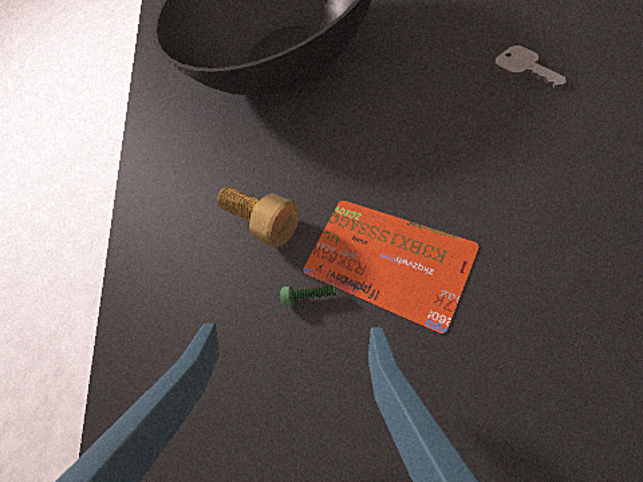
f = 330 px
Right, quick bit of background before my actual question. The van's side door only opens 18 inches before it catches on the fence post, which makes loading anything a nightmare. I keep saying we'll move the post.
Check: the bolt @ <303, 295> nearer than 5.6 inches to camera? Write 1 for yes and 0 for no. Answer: 0
